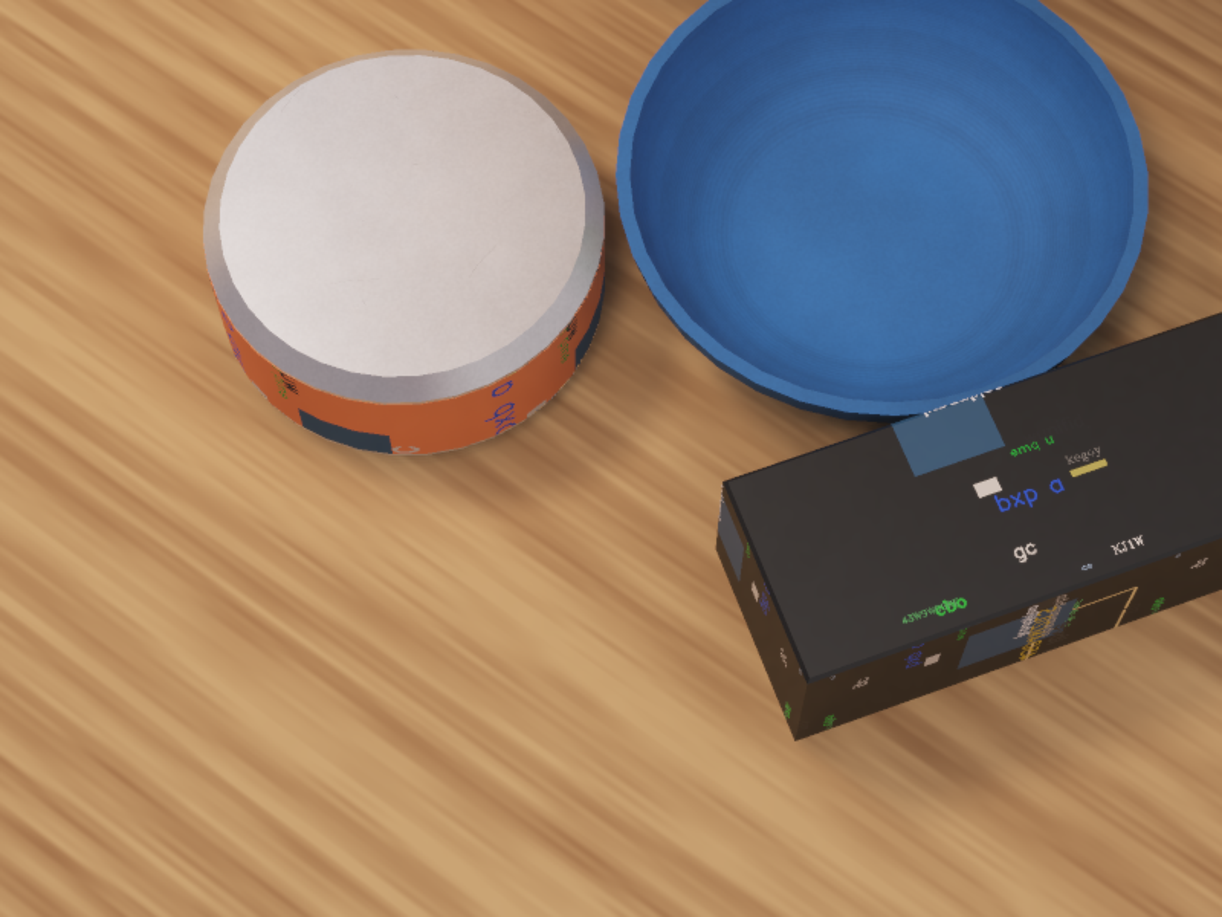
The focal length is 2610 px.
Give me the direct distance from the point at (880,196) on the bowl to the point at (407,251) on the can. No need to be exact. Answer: Straight line: 4 inches.
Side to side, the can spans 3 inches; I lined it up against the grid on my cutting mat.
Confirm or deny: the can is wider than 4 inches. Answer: no
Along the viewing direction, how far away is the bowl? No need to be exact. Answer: Depth: 21 inches.
